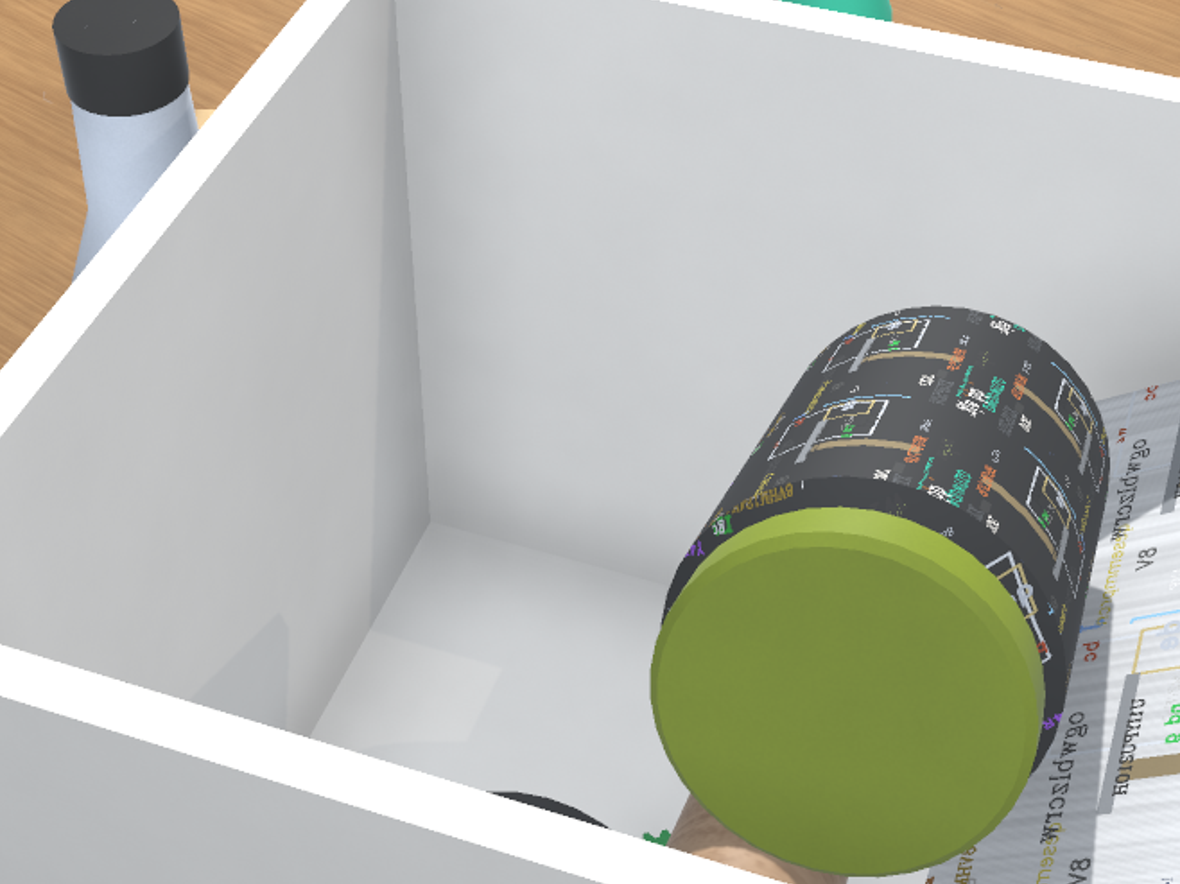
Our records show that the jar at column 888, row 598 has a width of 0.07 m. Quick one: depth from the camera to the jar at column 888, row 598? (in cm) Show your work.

Actual size = 7.0 cm, as given
Edge pixels: (732, 486), (1065, 701)
Apparent size = sqrt((1065 - 732)**2 + (701 - 486)**2) = 396 px
Focal length ~ 1920 px
Distance from the camera = focal length * actual size / apparent size = 1920 * 7.0 / 396 = 33.9 cm
